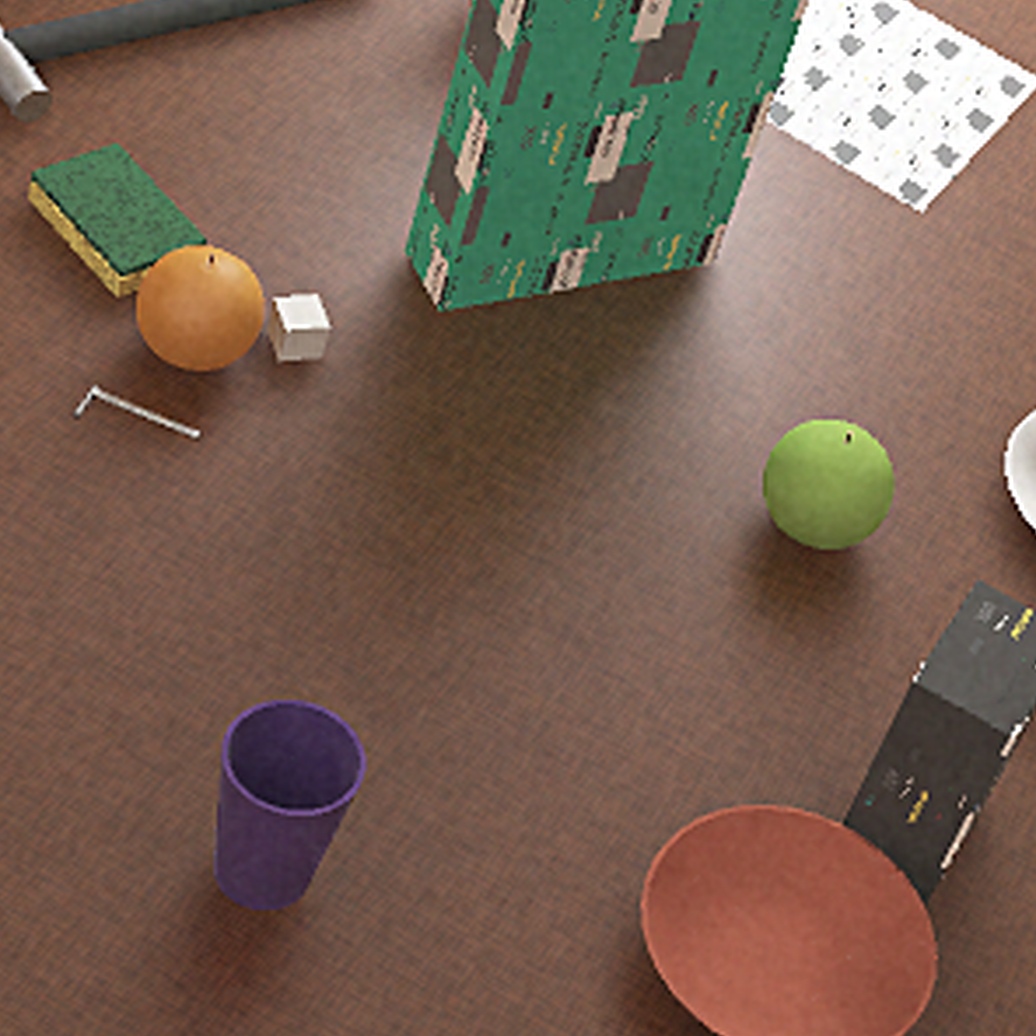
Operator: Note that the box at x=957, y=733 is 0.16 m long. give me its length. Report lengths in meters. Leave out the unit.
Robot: 0.16
